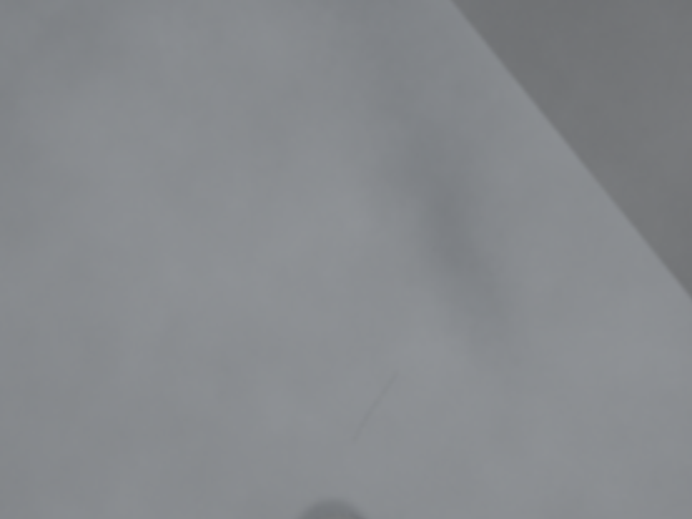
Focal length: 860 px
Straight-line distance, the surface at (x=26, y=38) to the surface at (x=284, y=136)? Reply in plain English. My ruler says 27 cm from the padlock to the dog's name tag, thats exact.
Straight line: 10.7 cm.
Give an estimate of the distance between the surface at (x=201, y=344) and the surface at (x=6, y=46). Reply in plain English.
~13.4 cm
